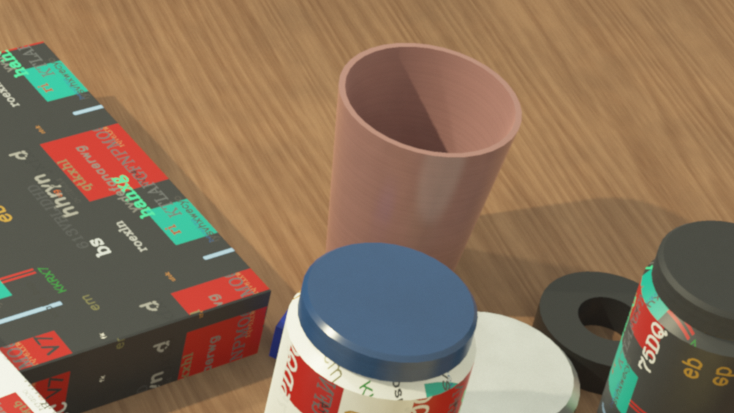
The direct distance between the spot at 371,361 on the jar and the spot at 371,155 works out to 0.18 m.
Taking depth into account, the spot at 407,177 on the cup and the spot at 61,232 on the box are 0.16 m apart.
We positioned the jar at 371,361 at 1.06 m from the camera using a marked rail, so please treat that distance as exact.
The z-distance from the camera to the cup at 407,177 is 1.21 m.
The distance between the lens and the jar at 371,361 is 1.06 m.
